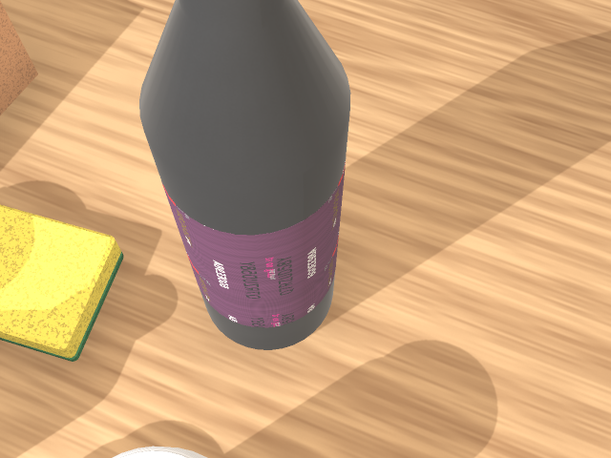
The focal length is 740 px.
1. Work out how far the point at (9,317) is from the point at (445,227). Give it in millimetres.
approx. 255 mm
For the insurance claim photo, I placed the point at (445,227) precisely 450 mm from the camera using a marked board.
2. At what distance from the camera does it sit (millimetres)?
450 mm
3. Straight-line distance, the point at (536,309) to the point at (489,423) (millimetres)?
approx. 73 mm
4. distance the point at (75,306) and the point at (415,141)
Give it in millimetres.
approx. 233 mm
